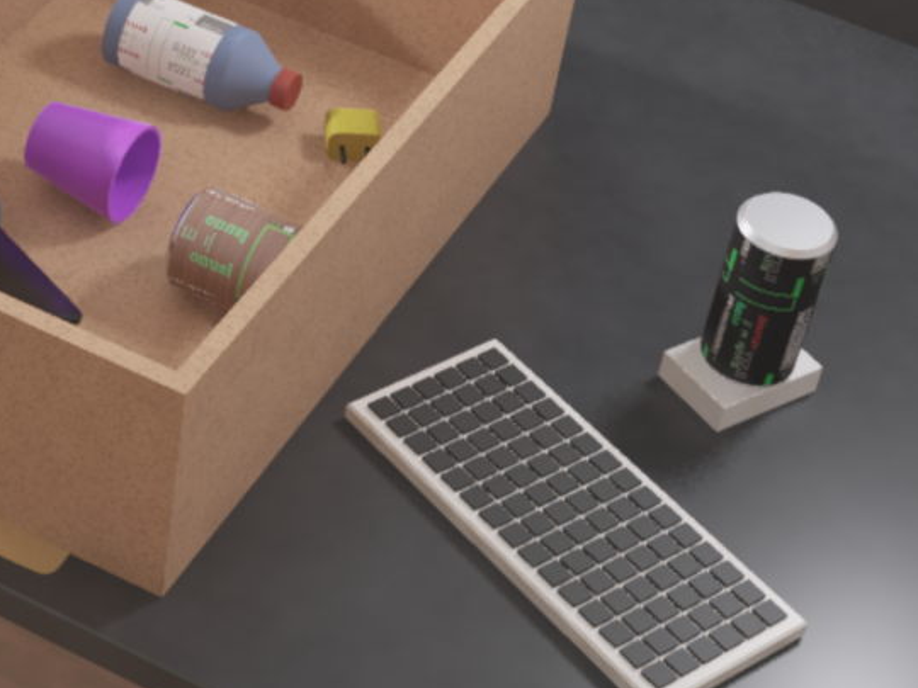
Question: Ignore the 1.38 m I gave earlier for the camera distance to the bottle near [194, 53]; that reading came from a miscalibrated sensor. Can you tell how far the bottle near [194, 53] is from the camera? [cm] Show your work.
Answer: Real size ≈ 15.6 cm
Opposite edges: (107, 18), (298, 94)
Apparent size = √((298 - 107)² + (94 - 18)²) = 206 px
Focal length ≈ 2520 px
Depth = focal length · real size / apparent size = 2520 · 15.6 / 206 = 190.8 cm
